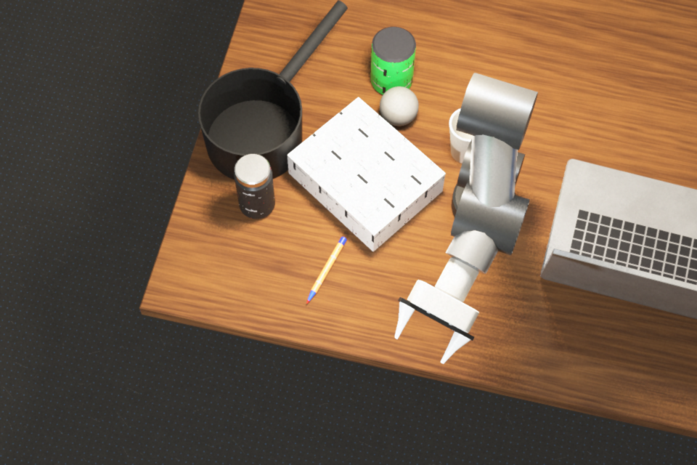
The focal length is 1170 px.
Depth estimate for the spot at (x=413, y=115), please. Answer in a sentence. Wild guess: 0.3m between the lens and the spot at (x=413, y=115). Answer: The distance from the camera to the spot at (x=413, y=115) is 1.97m.
